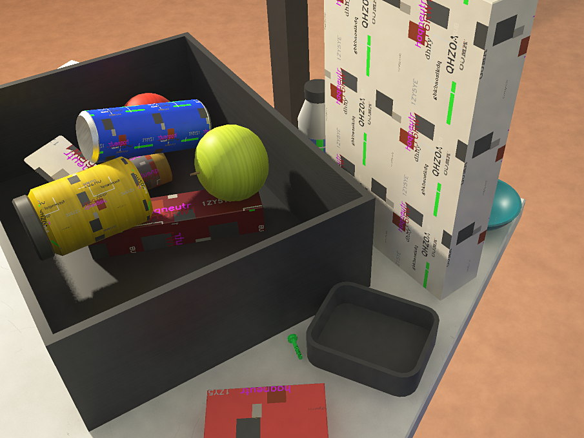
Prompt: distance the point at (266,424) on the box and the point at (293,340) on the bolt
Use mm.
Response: 104 millimeters.

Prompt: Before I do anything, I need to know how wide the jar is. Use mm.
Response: 69 millimeters.

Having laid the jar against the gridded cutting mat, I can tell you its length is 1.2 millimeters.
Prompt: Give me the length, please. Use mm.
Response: That 1.2 millimeters doesn't fit this picture. I'd estimate 116 millimeters.

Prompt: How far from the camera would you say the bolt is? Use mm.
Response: 616 millimeters.

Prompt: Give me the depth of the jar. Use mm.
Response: 619 millimeters.

